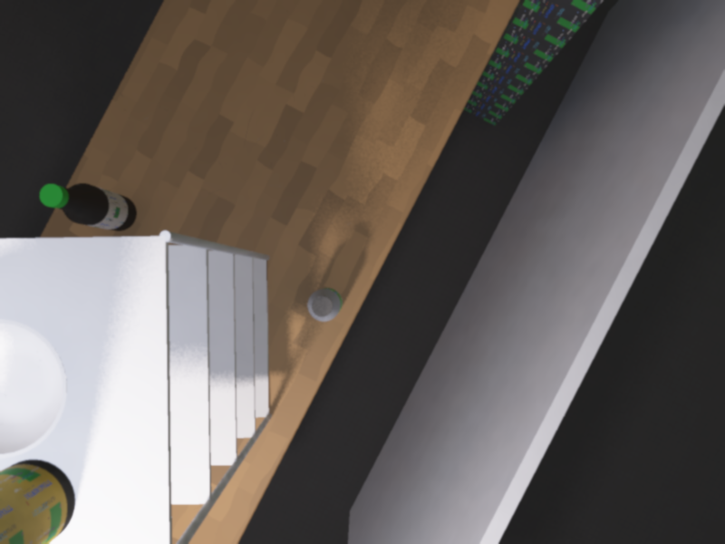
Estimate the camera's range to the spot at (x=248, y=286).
Close to 92cm.

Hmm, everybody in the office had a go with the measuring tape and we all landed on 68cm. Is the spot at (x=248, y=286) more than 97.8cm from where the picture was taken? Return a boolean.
false

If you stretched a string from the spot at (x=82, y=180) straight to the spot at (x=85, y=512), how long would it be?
51.4cm

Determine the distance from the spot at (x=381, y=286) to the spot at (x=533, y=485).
I get 54.7cm.

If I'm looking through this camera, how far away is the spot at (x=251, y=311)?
That's 68cm.

